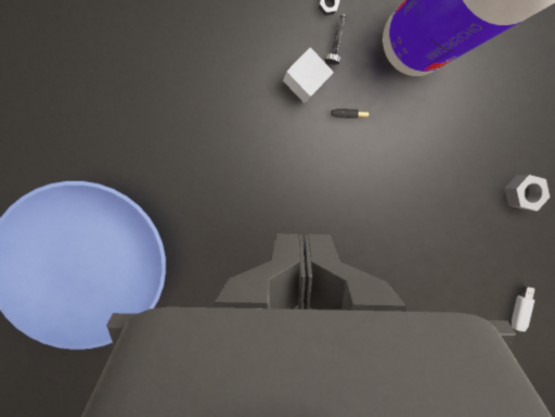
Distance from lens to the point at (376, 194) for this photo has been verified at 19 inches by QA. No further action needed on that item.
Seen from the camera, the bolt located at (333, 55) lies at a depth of 17.5 inches.
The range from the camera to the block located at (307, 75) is 16.6 inches.
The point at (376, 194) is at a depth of 19 inches.
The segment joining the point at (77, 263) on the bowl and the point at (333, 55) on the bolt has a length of 16.1 inches.
